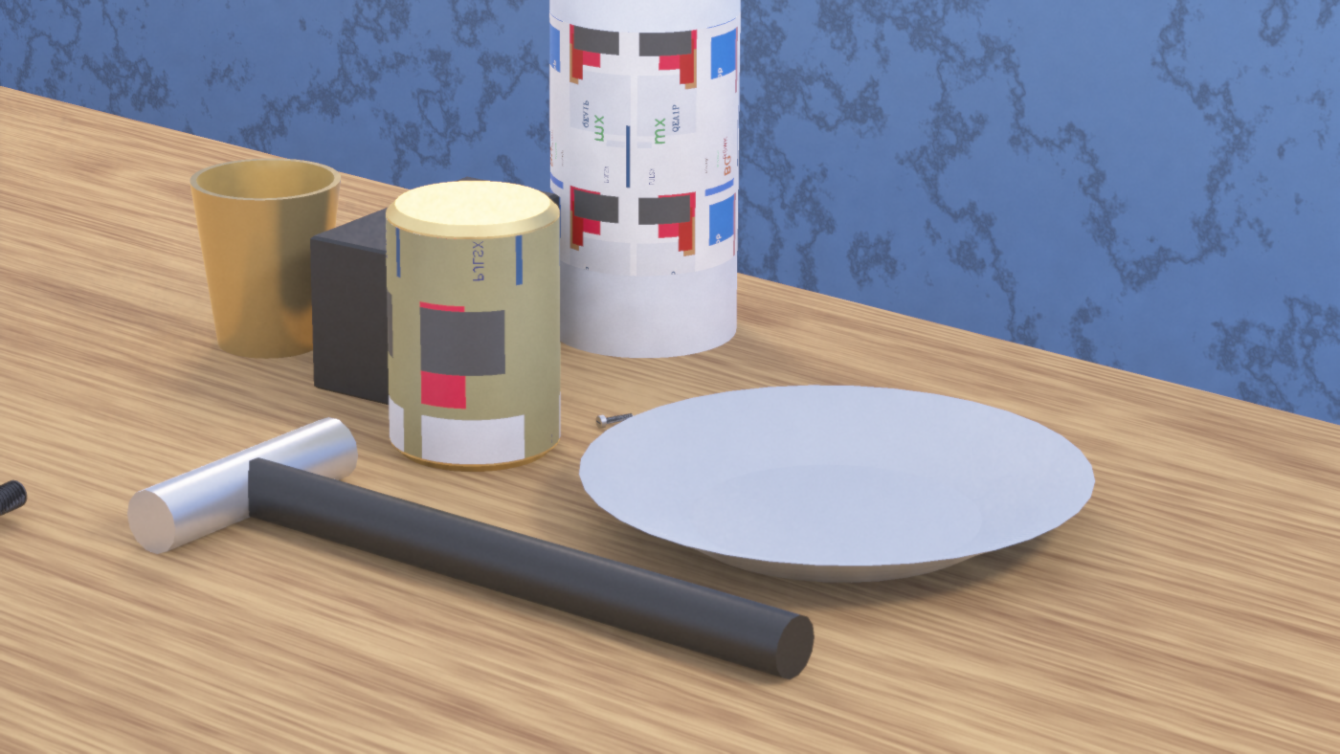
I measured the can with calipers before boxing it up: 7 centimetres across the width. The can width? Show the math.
True size = 7.0 cm (given)
So the width is 7.0 cm.
